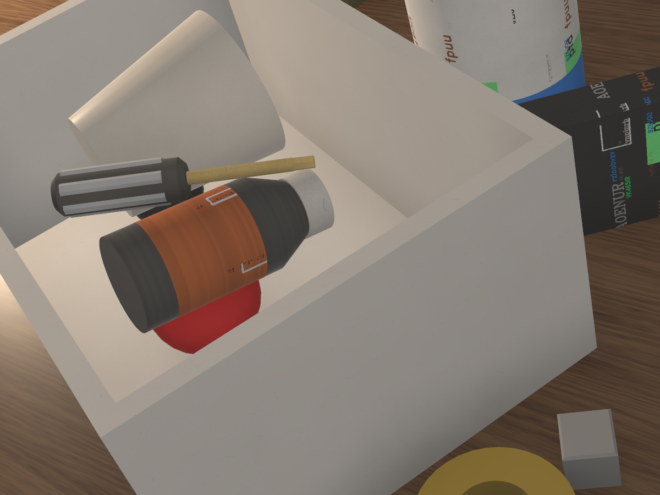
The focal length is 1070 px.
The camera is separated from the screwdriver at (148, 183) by 48 cm.
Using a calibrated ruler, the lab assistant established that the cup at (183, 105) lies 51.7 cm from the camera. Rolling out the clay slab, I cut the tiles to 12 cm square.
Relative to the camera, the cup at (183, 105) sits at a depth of 51.7 cm.
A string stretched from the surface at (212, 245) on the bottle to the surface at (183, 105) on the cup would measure 9.9 cm.
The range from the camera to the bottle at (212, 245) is 44.9 cm.
